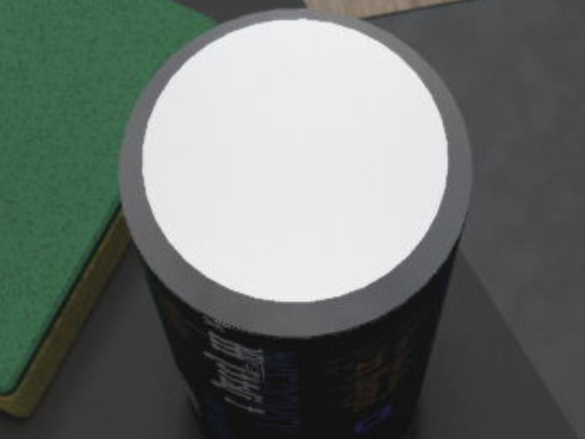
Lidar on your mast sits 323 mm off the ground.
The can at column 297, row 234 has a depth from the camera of 221 mm.
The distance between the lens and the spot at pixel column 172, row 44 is 351 mm.
